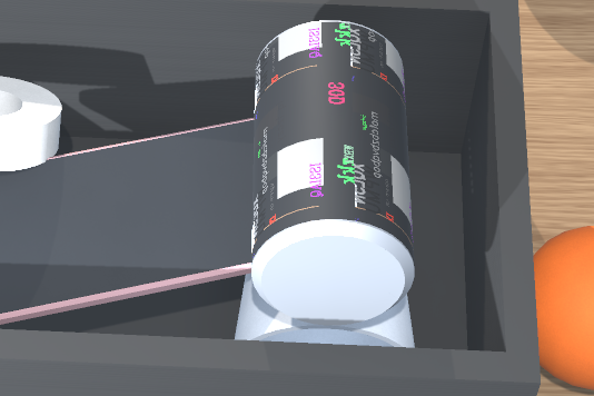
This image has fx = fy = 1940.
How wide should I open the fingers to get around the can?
6.4 cm
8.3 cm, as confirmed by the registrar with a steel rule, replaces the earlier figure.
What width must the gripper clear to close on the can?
8.3 cm
